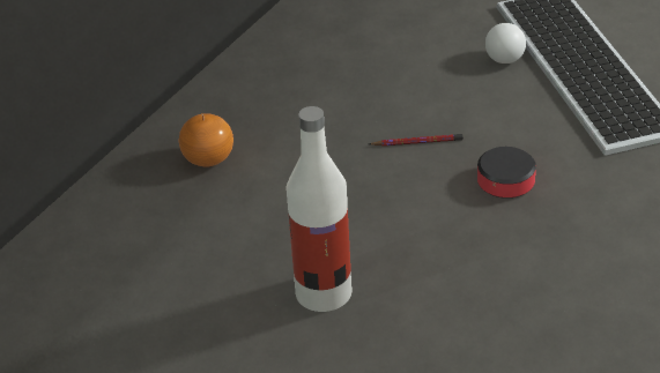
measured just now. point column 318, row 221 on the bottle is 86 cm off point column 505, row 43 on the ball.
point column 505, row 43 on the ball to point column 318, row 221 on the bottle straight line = 86 cm
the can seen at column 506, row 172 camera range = 267 cm
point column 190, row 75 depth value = 319 cm
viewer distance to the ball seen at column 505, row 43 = 298 cm
